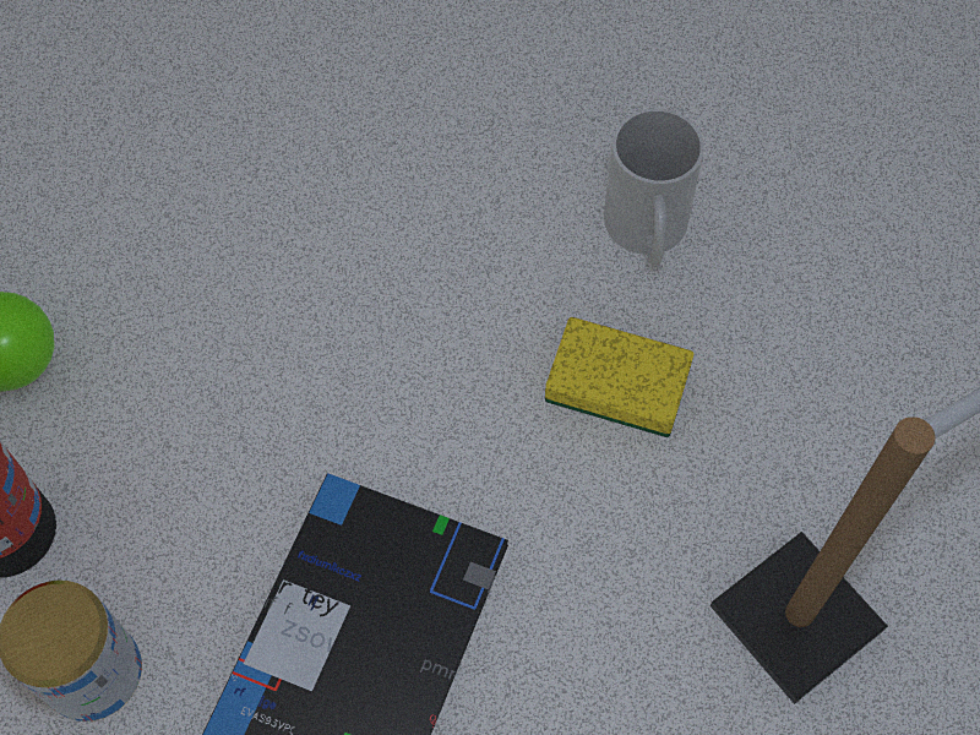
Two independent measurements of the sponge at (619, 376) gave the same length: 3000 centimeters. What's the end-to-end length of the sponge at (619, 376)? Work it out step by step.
3000 centimeters can't be right, so I'll go by the picture.
Depth ~ 112.7 cm
Endpoints: (555, 357), (682, 395)
Size in the image = sqrt((682 - 555)**2 + (395 - 357)**2) = 133 px
Focal length ~ 1420 px
Physical size = depth * size in the image / focal length = 112.7 * 133 / 1420 = 10.6 cm
